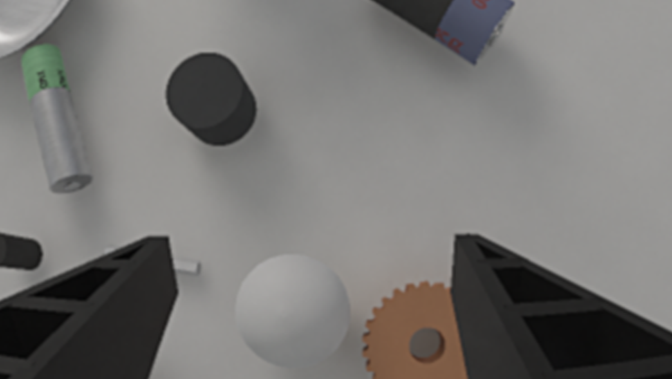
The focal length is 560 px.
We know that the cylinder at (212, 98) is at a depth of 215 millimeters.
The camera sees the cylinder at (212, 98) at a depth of 215 millimeters.
